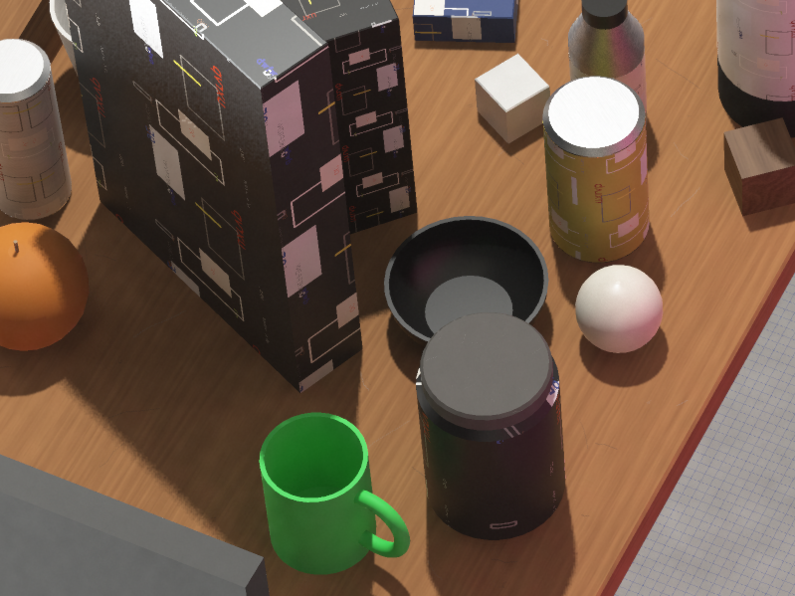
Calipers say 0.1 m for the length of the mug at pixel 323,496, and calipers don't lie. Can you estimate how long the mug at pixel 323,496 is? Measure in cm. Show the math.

True size = 10.0 cm, as given
Answer: 10.0 cm
